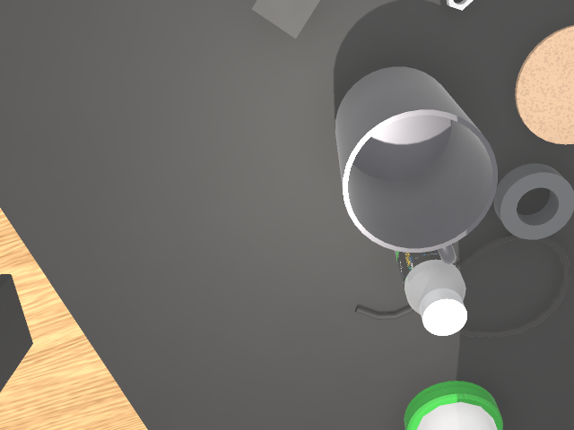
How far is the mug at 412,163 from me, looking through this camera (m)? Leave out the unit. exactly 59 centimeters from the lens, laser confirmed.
0.59
